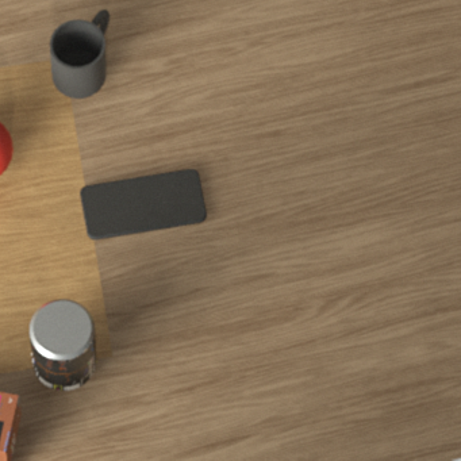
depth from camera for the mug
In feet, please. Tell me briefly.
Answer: I'd estimate 12.6 ft.
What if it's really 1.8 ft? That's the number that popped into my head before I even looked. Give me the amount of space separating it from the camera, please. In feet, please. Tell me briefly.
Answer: Depth: 12.6 ft.
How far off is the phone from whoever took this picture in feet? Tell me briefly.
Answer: 12.3 ft.
